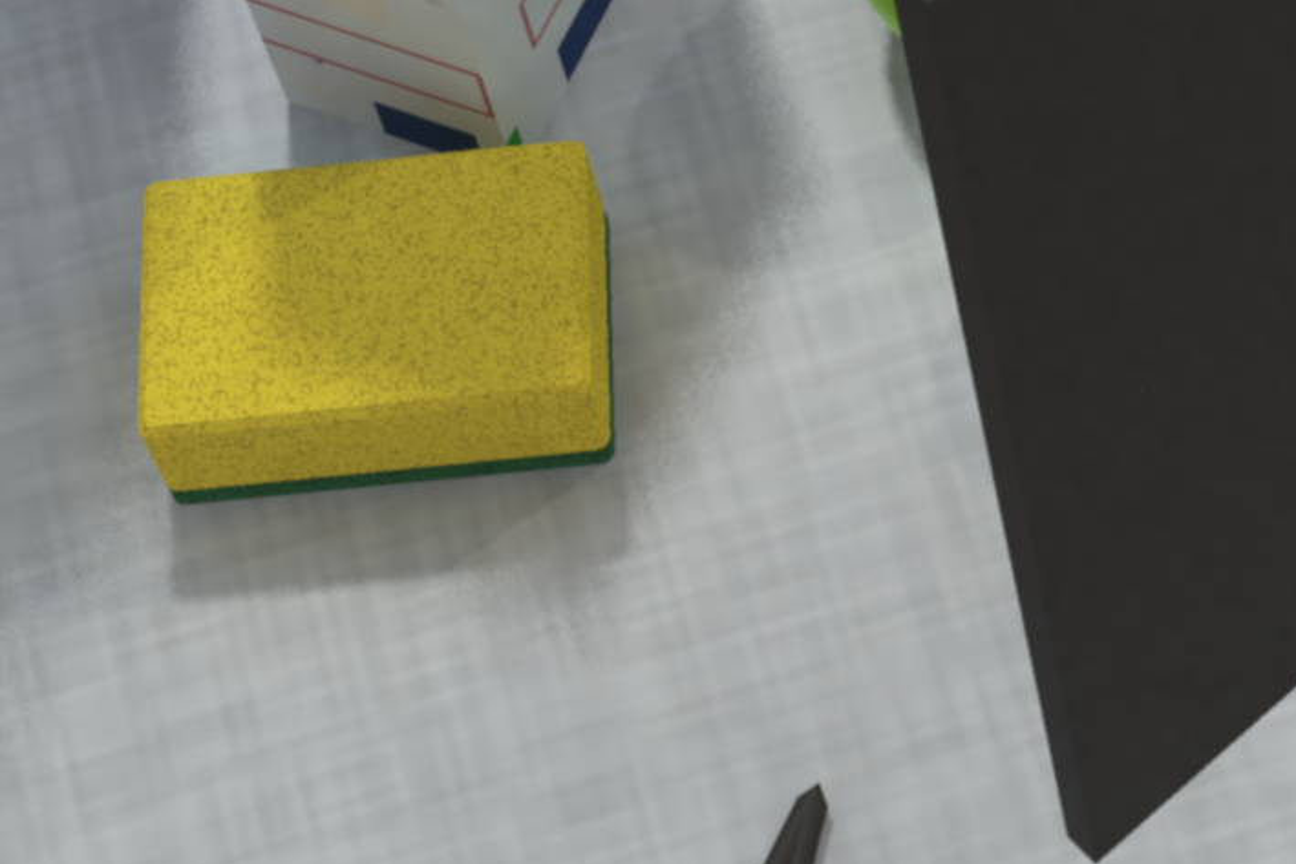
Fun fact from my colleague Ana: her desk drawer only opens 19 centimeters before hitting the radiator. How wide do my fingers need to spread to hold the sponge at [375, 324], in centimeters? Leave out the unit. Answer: 7.2
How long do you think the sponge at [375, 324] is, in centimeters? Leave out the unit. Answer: 10.3
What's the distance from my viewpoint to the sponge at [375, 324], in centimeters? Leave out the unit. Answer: 111.3
